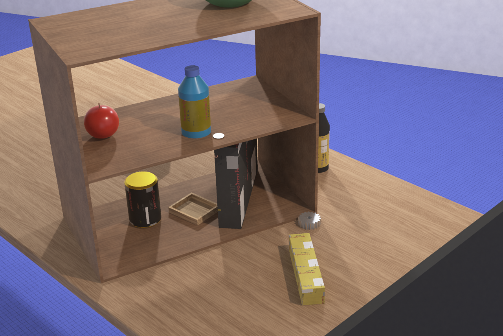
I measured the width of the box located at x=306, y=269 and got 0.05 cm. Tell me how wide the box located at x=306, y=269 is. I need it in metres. I think there's been a mix-up: it looks like 0.05m, not 0.05 cm.
